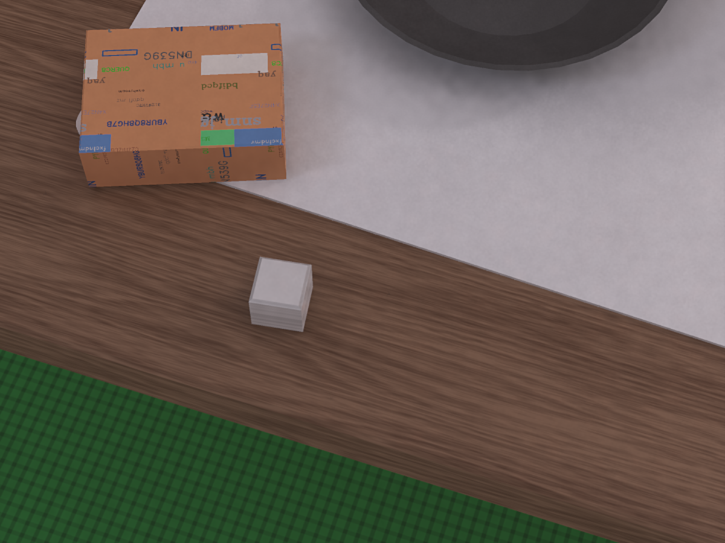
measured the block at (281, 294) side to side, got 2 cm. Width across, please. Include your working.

Actual span ≈ 2.0 cm (given)
There's nothing to calculate: the width is 2.0 cm.
